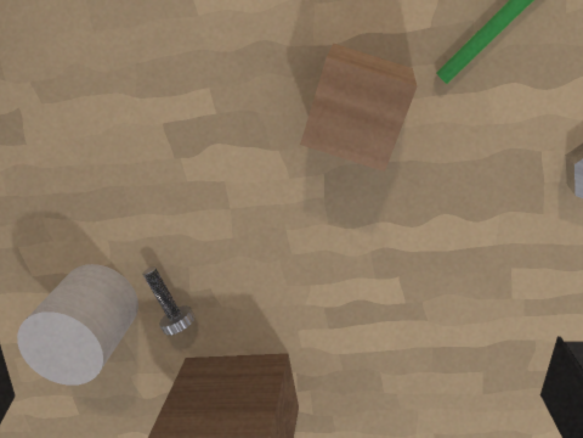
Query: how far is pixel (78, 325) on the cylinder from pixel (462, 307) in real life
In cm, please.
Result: ~14.6 cm
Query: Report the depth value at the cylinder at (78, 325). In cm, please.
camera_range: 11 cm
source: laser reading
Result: 11 cm
